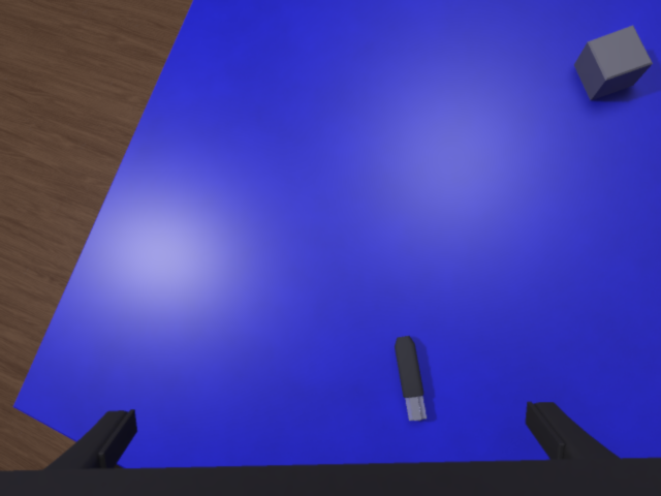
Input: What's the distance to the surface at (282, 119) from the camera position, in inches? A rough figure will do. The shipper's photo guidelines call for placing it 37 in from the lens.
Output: 15 in.
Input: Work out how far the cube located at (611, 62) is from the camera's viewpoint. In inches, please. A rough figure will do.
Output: 12 in.
